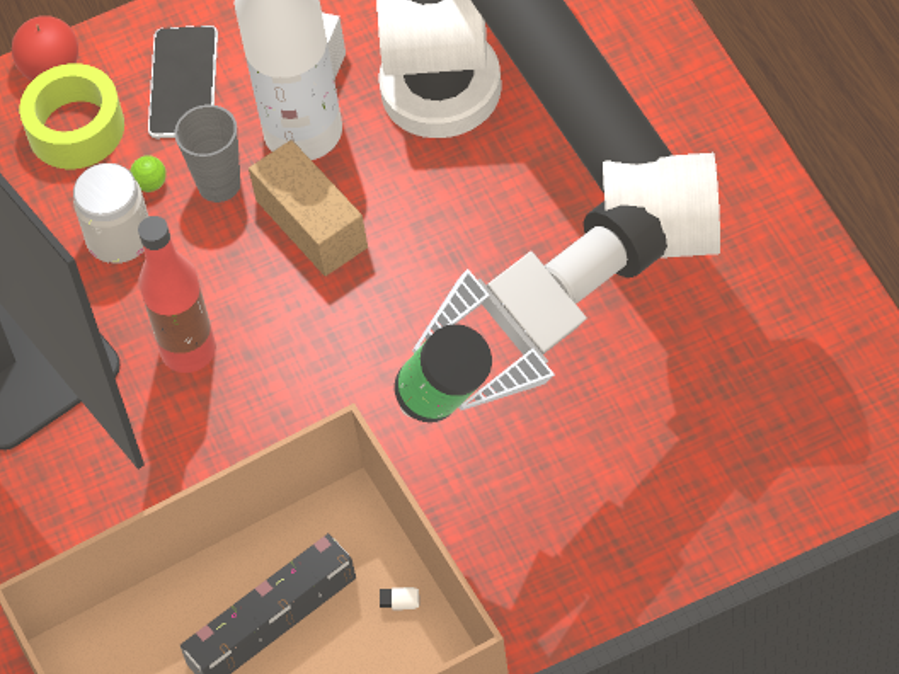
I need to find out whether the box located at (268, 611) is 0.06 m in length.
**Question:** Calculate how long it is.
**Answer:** 0.19 m

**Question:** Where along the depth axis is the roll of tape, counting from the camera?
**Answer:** 3.27 m

